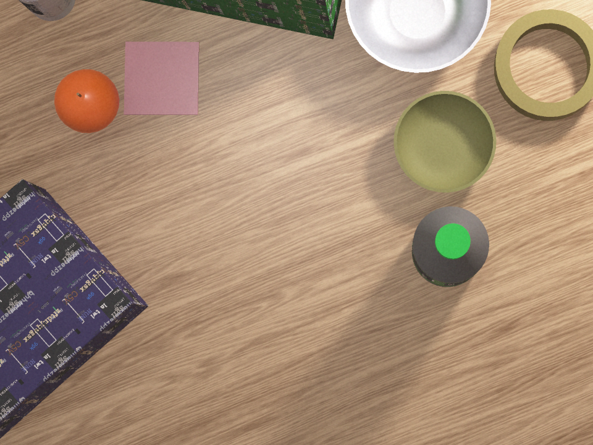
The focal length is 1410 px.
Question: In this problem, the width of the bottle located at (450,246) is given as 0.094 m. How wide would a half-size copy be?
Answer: 0.047 m

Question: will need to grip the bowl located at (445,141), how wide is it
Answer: roughly 0.128 m

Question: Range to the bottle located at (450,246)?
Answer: roughly 1.599 m

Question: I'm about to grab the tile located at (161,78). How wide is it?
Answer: roughly 0.094 m

